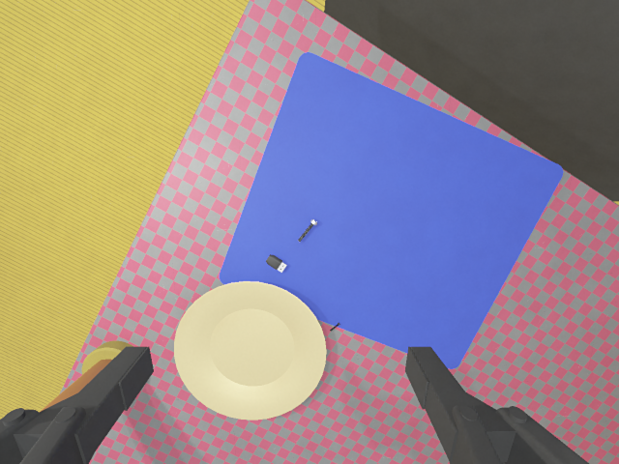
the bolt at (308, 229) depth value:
16 inches
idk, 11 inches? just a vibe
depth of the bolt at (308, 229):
16 inches
